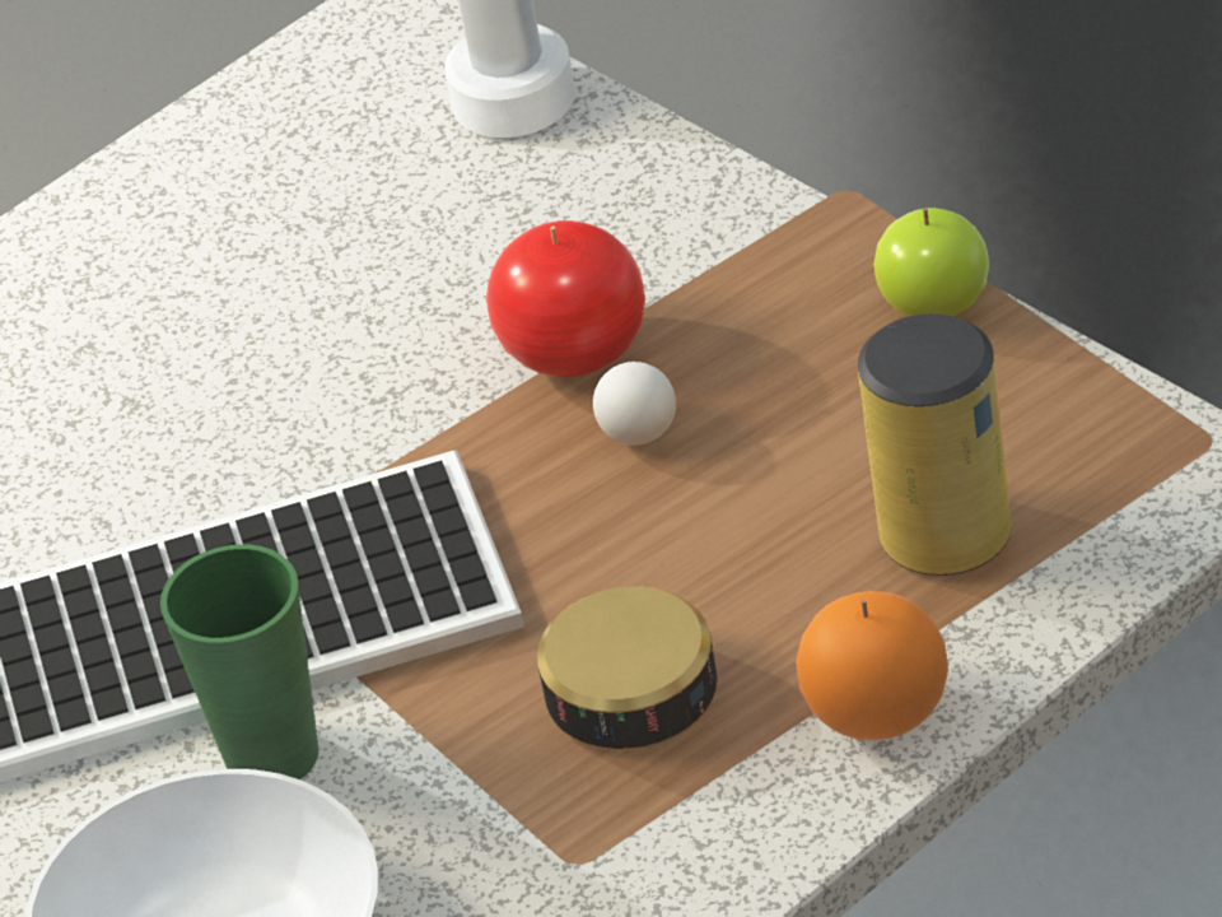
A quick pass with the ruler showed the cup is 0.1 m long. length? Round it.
0.1 m.

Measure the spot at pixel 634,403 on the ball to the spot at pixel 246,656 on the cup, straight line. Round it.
0.3 m.

